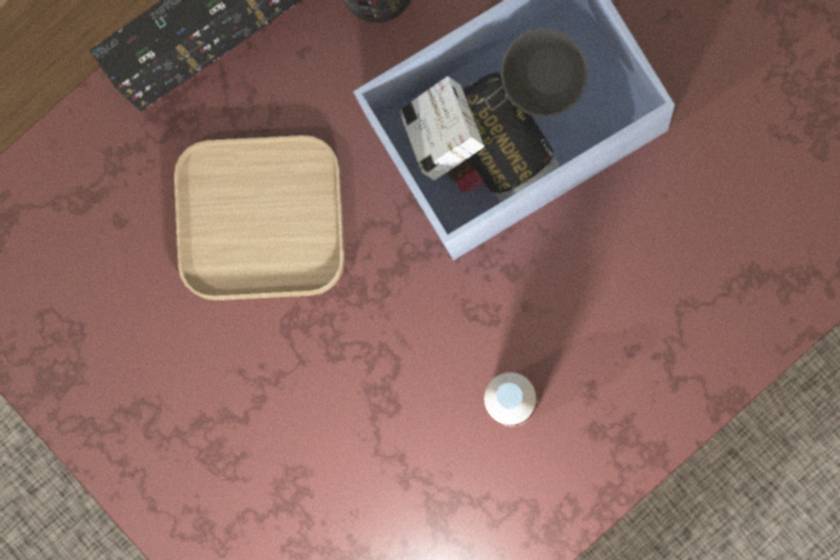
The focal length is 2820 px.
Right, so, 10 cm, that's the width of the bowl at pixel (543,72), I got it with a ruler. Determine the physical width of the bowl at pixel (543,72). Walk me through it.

True span ~ 10.0 cm (given)
So the width is 10.0 cm.
